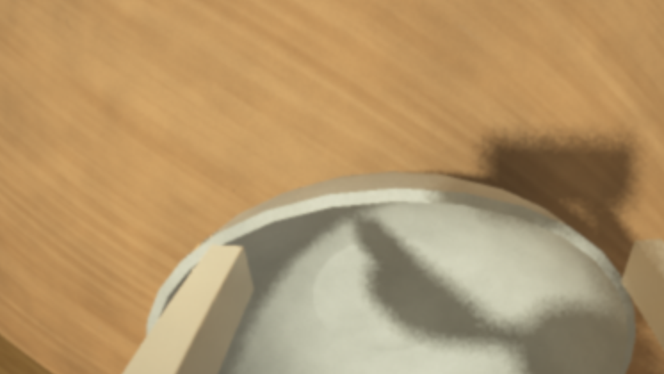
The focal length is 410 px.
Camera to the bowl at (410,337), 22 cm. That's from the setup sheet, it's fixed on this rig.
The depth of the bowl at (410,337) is 22 cm.
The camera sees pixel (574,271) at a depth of 14 cm.
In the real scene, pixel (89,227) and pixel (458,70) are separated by 22 cm, point to point.
